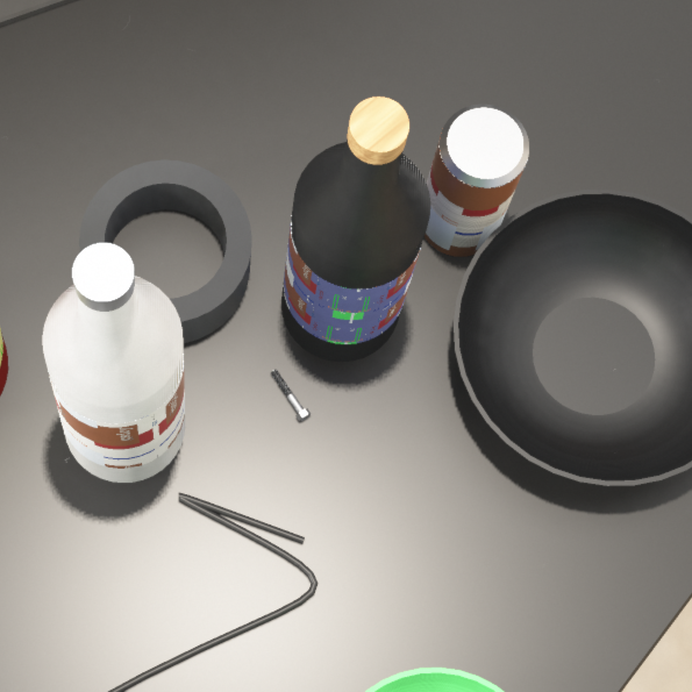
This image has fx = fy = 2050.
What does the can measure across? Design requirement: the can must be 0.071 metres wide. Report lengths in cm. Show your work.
Distance from the camera ≈ 121.5 cm
Endpoints: (432, 164), (512, 196)
Apparent size = √((512 - 432)² + (196 - 164)²) = 86 px
True size = distance from the camera · apparent size / focal length = 121.5 · 86 / 2050 = 5.1 cm
